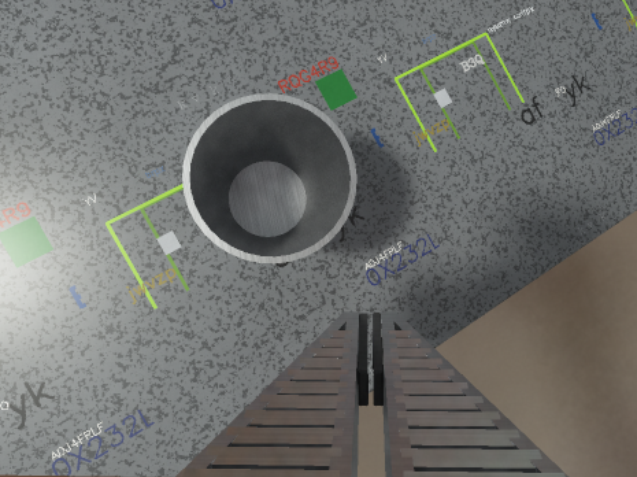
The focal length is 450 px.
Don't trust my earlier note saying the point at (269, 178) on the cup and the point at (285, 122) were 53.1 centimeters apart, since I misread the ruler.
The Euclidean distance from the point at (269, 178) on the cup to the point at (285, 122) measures 6.4 centimeters.
